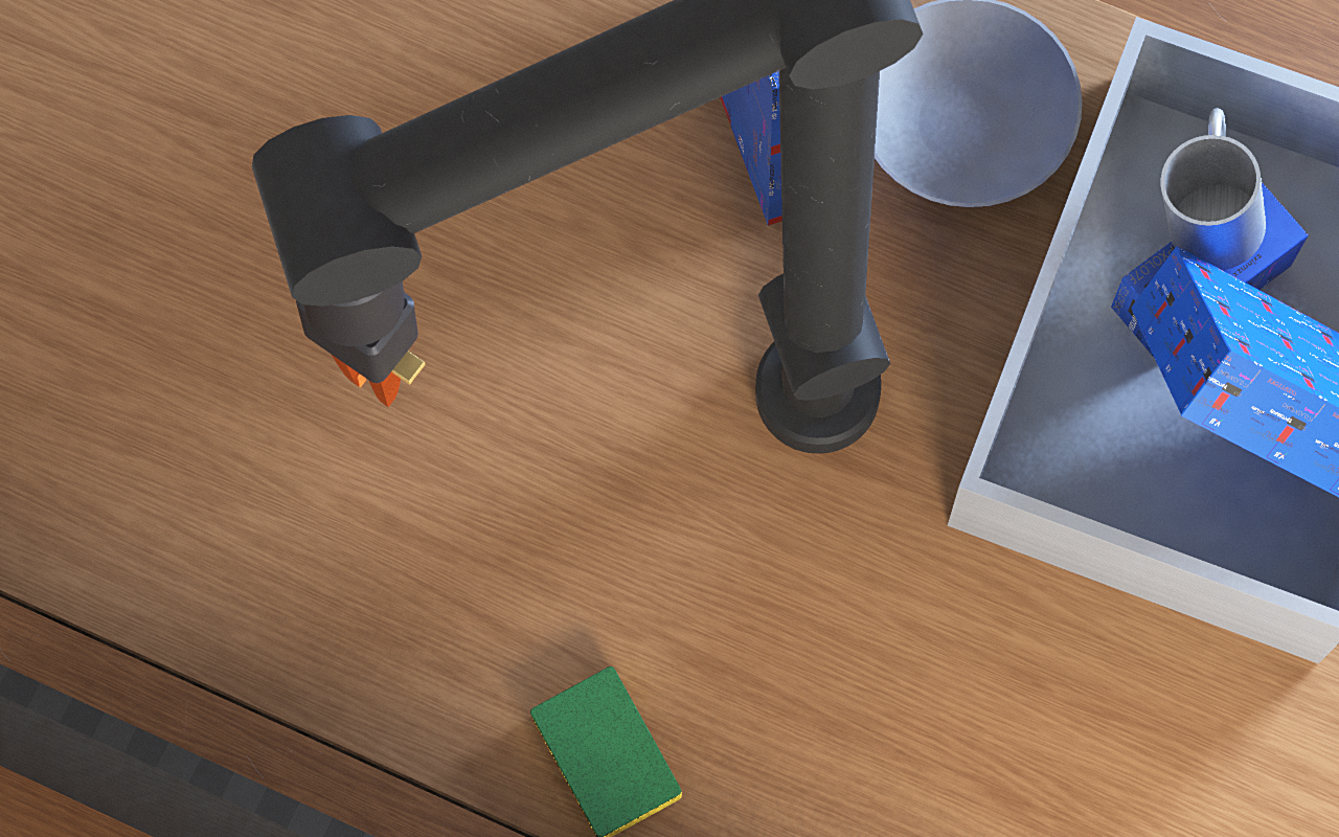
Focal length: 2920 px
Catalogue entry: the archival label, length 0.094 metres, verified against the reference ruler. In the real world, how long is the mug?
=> 0.11 metres
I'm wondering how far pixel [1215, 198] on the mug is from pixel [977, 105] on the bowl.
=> 0.22 metres
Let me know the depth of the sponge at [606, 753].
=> 2.19 metres
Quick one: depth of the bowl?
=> 2.35 metres
